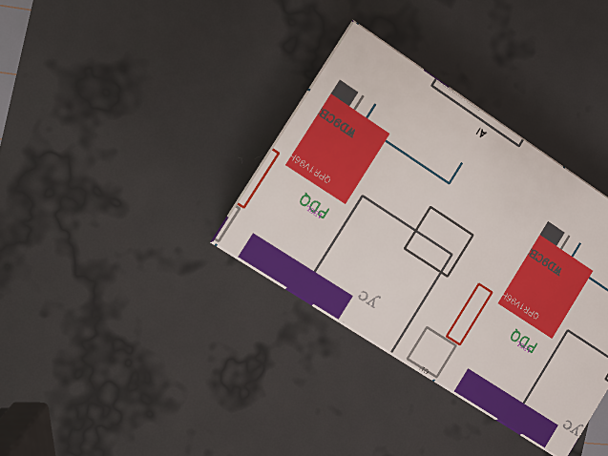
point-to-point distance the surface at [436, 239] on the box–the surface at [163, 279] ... 105 mm
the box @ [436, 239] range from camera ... 179 mm
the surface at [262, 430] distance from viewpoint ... 214 mm
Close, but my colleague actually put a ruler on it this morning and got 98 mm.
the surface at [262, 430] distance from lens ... 98 mm
